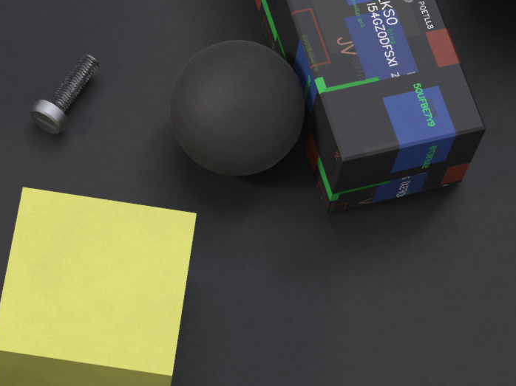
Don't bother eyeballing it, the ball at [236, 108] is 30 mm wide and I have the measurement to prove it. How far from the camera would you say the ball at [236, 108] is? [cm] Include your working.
True span ≈ 3.0 cm, as given
Edge pixels: (171, 97), (303, 117)
Span in pixels = √((303 - 171)² + (117 - 97)²) = 134 px
Focal length ≈ 1750 px
Distance = focal length × true span / span in pixels = 1750 × 3.0 / 134 = 39.2 cm
